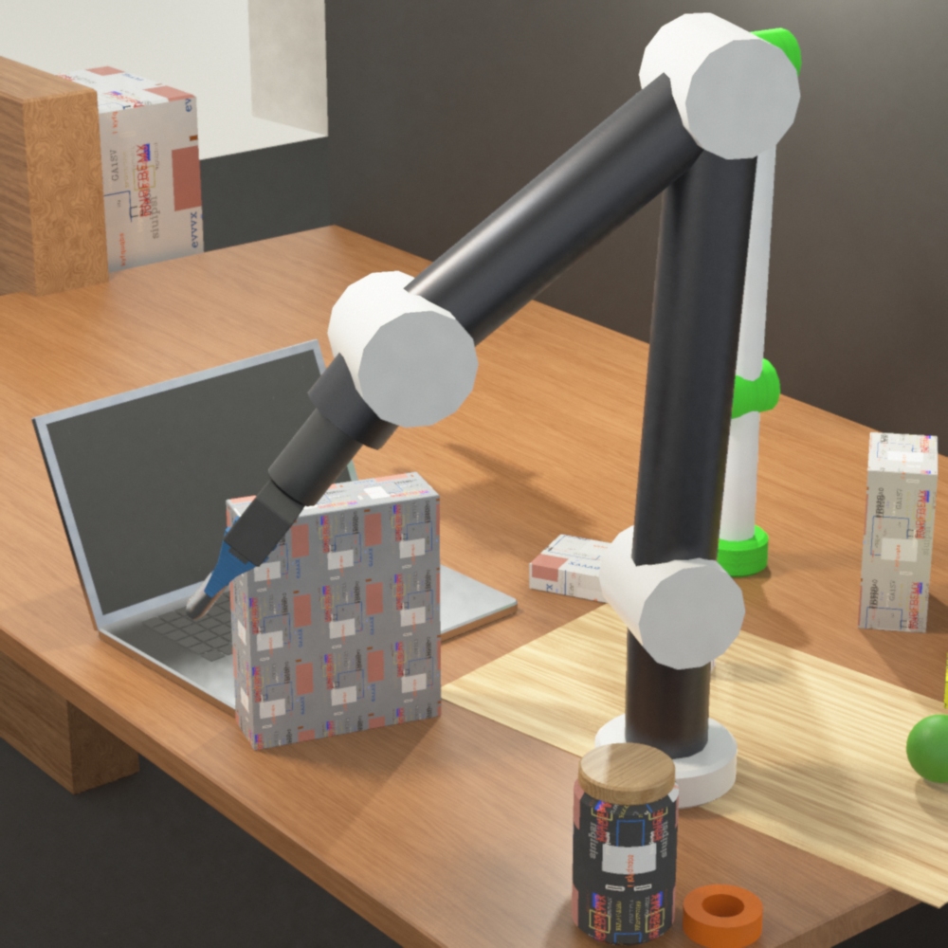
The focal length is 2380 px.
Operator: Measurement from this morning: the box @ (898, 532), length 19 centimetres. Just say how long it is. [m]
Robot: Based on your figure, 0.19 m.
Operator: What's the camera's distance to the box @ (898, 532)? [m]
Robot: The depth is 2.27 m.
